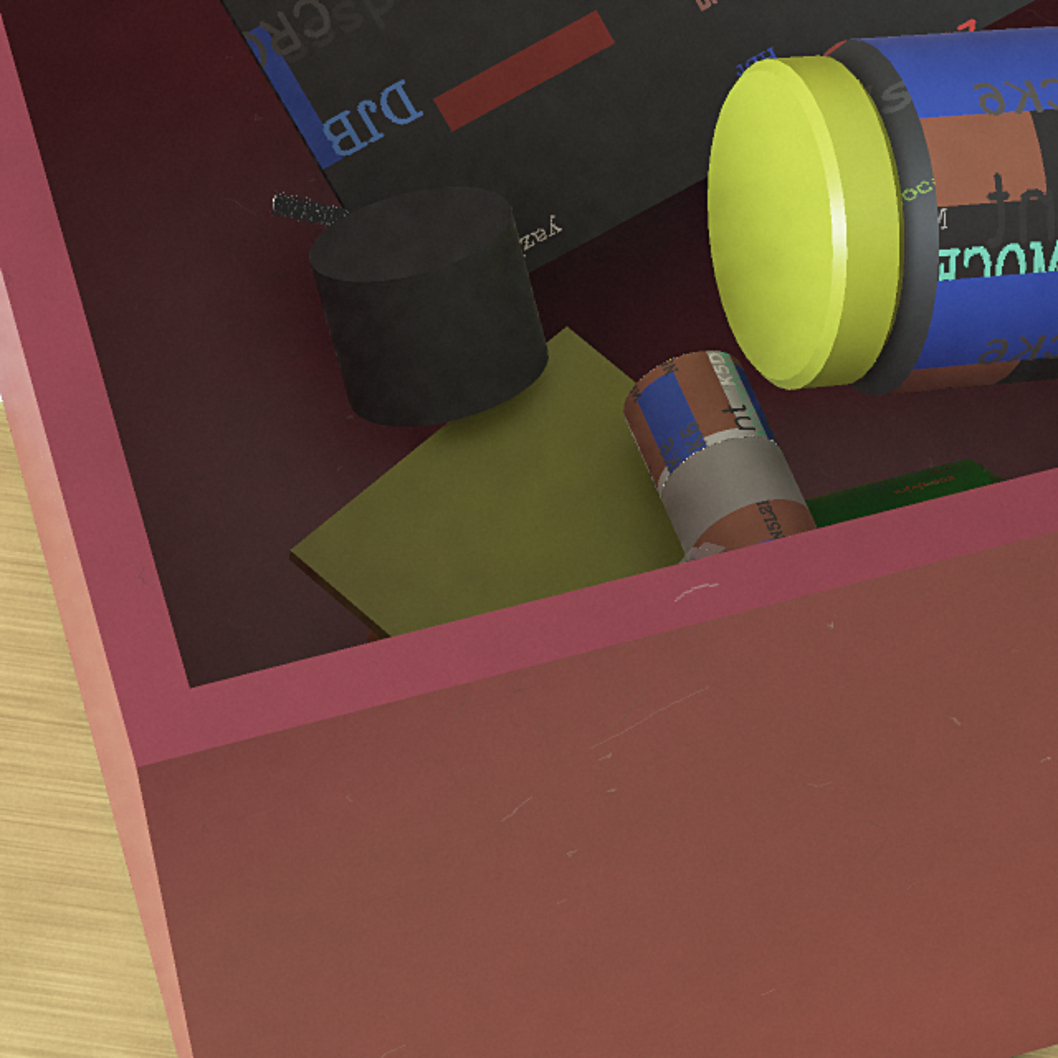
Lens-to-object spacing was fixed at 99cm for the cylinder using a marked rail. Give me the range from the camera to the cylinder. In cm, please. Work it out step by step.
Distance from the camera = 99.0 cm (from the question)
There's nothing to calculate: the depth is 99.0 cm.
